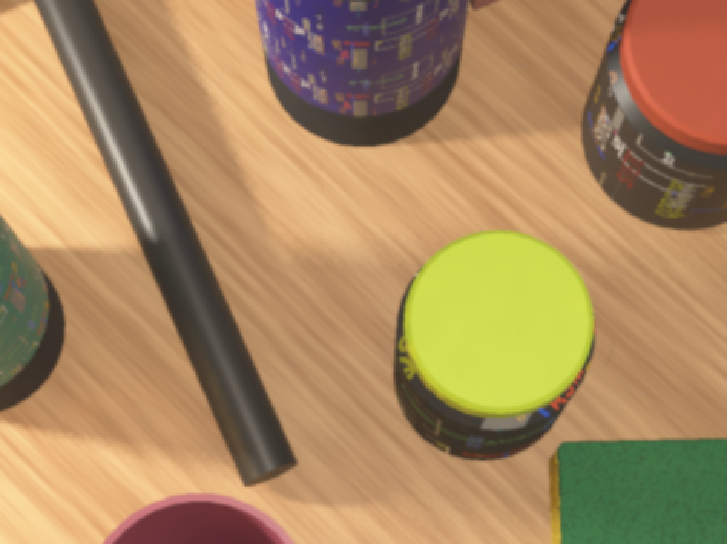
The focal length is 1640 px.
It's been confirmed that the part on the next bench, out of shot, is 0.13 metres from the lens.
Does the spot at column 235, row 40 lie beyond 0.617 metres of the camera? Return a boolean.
True
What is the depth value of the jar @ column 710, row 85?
0.626 metres
